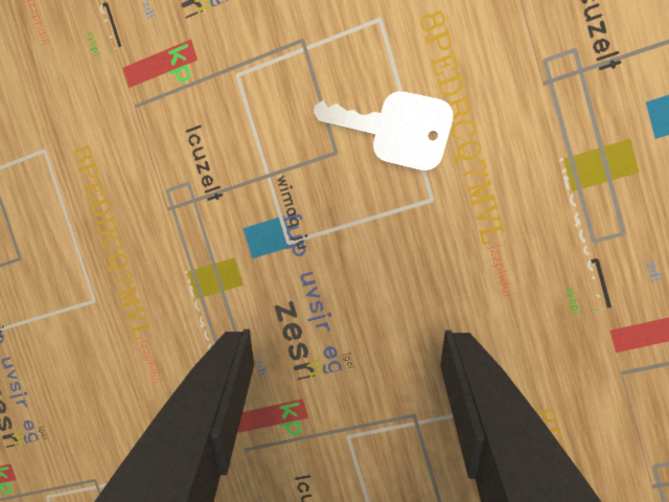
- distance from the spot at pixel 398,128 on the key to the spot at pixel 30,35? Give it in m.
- 0.168 m
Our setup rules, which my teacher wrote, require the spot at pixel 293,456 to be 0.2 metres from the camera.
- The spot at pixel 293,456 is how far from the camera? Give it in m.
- 0.201 m
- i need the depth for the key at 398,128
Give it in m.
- 0.175 m
